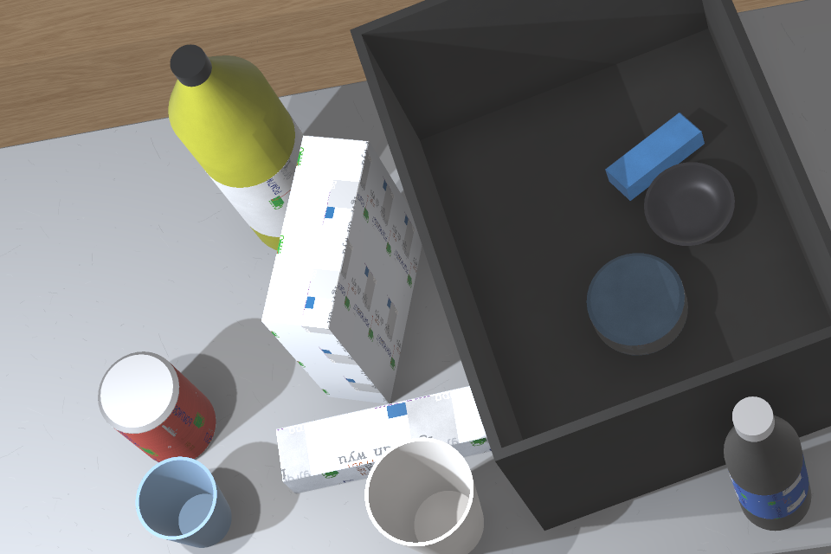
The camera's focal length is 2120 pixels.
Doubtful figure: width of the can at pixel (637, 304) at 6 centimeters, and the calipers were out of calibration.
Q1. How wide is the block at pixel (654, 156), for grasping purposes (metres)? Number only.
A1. 0.03

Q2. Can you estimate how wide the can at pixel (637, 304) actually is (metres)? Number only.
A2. 0.08

